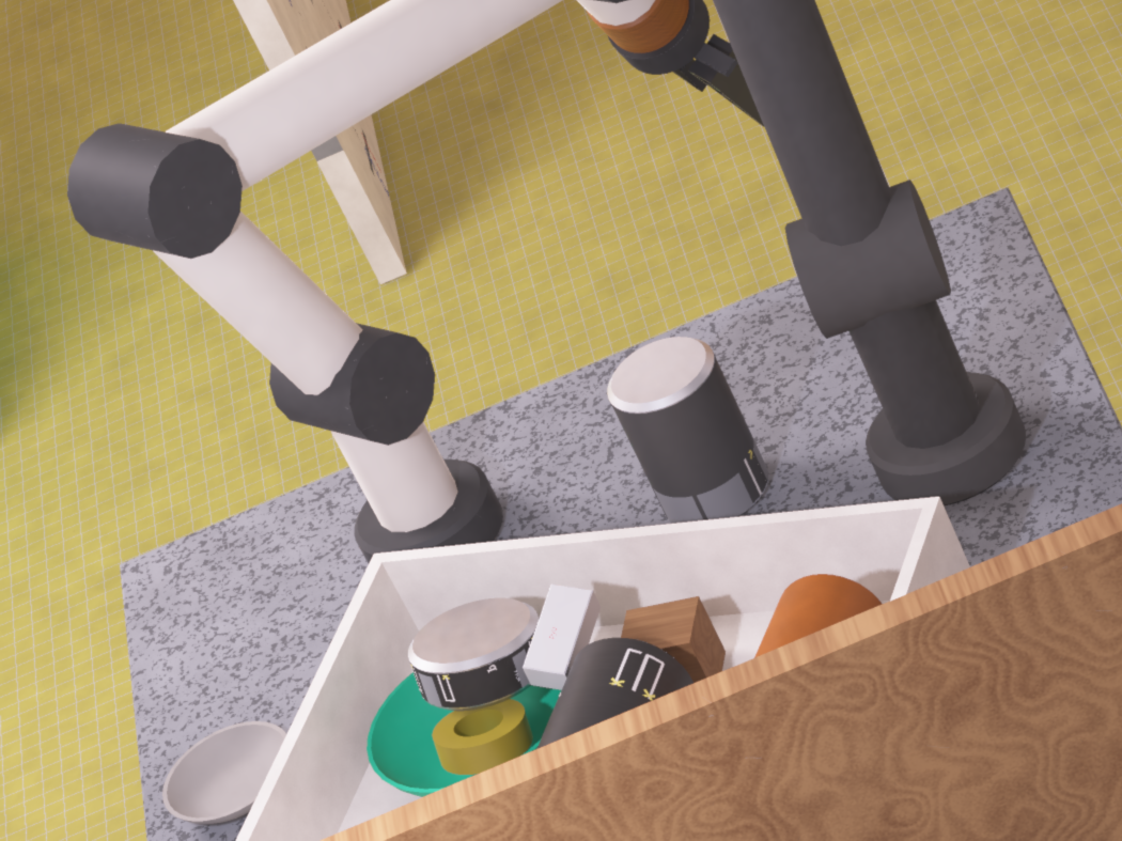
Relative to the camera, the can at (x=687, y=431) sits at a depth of 2.68 meters.
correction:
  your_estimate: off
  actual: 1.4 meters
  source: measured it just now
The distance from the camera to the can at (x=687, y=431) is 1.4 meters.
